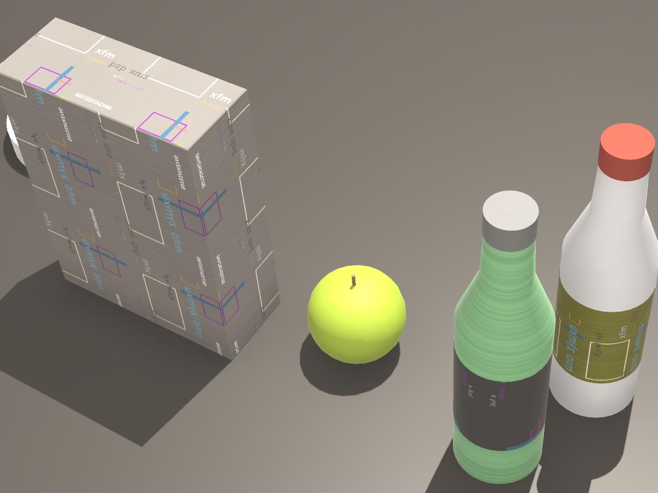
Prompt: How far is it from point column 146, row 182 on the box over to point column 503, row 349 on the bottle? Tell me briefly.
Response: They're about 10 in apart.

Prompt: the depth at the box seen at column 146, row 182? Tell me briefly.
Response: I'd estimate 31.5 in.

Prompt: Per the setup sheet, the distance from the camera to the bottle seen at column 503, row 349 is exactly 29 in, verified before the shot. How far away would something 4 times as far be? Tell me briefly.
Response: That comes to 116 in.

